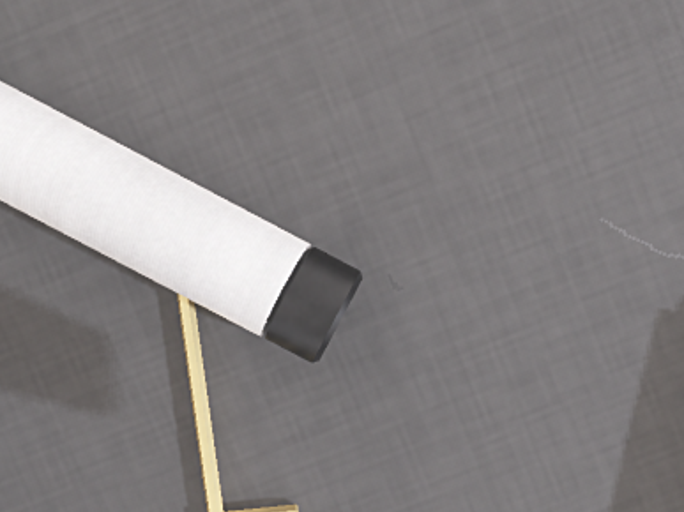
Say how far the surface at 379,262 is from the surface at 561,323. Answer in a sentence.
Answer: In the real scene, the surface at 379,262 and the surface at 561,323 are separated by 4 centimetres, point to point.
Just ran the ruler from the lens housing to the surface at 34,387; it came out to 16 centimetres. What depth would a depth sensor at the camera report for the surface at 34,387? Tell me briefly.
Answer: The depth of the surface at 34,387 is 16 centimetres.
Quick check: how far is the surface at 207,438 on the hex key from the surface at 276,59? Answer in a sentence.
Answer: The distance from the surface at 207,438 on the hex key to the surface at 276,59 is 7 centimetres.
